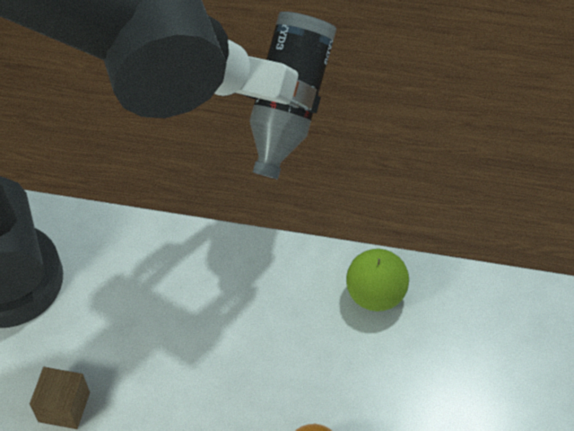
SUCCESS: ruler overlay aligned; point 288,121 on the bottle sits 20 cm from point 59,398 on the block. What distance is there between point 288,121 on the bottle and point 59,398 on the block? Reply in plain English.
20 cm
